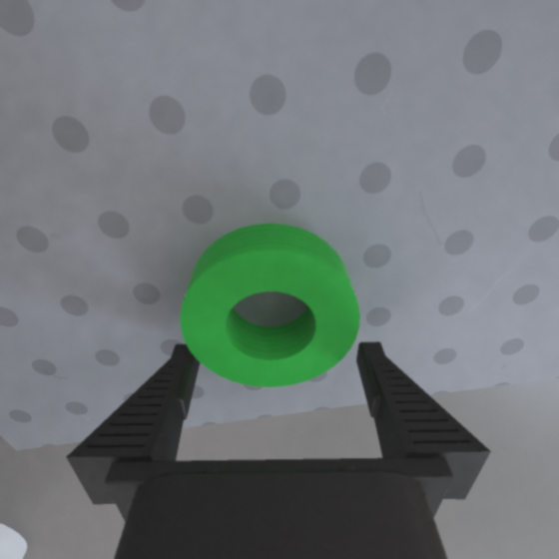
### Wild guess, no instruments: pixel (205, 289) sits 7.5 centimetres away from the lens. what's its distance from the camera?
11.5 centimetres

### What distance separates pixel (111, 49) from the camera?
9.4 centimetres

